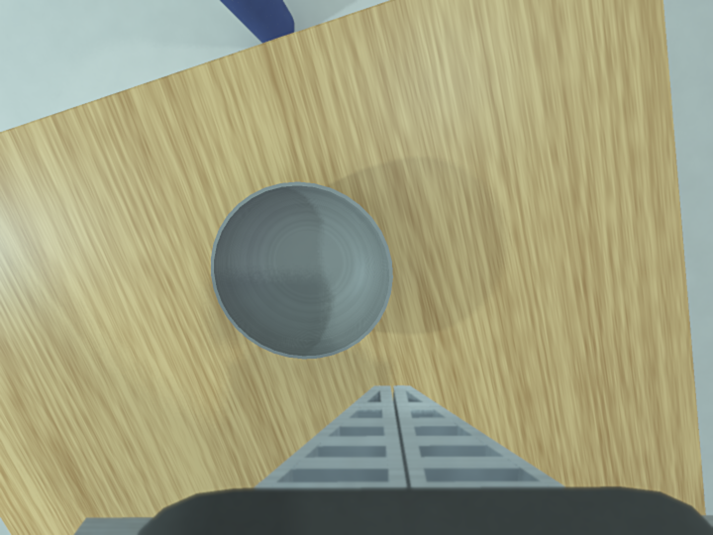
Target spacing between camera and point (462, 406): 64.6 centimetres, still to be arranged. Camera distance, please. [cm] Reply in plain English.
I'd say 42.6 centimetres.
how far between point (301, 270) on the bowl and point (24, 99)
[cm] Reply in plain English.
Just about 101.8 centimetres.
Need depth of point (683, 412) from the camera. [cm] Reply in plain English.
Looks like 41.4 centimetres.
